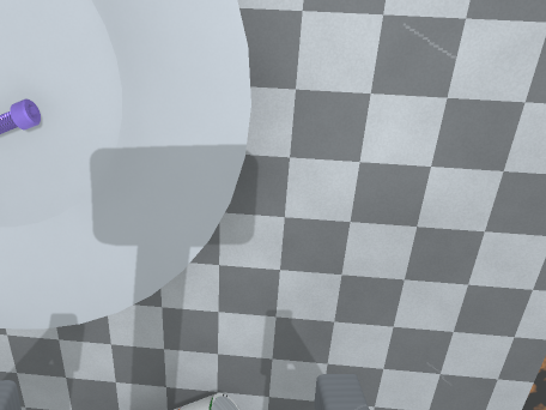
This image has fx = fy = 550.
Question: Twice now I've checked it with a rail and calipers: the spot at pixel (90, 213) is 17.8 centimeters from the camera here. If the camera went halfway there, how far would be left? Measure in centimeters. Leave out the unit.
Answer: 8.9

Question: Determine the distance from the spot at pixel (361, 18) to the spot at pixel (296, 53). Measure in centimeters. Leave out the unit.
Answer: 1.9

